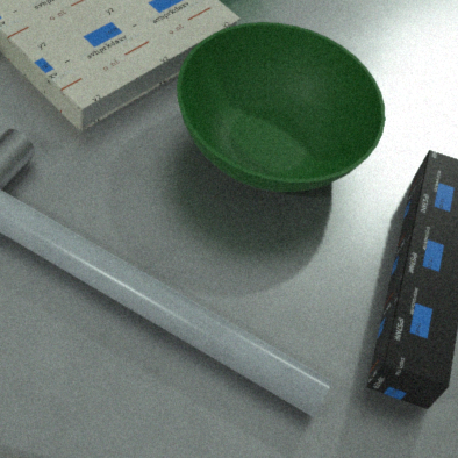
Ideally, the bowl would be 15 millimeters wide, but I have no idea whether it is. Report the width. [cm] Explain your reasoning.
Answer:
Distance ≈ 61.0 cm
Opposite edges: (179, 106), (384, 106)
Span in the image = 384 − 179 = 205 px
Focal length ≈ 830 px
Actual span = distance × span in the image / focal length = 61.0 × 205 / 830 = 15.1 cm
